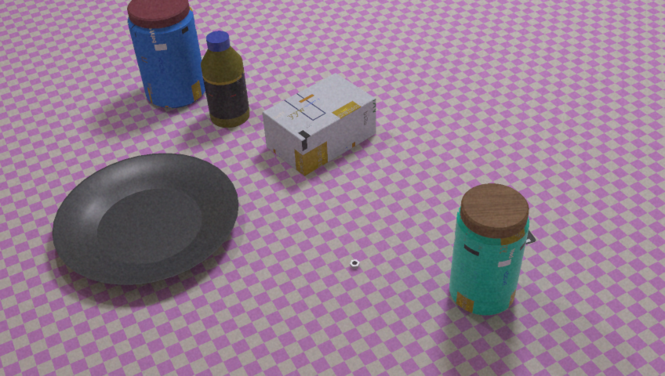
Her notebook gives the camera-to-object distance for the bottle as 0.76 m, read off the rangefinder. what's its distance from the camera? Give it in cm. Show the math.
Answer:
Distance from the camera: about 76.0 cm (as stated)
No estimate is needed, so the answer is 76.0 cm.
